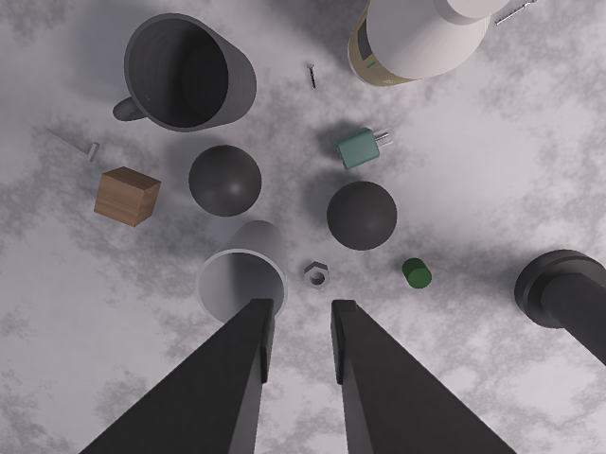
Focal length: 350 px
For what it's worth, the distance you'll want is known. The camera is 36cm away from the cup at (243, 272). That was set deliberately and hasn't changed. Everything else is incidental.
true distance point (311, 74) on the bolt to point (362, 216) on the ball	14cm.
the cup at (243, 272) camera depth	36cm.
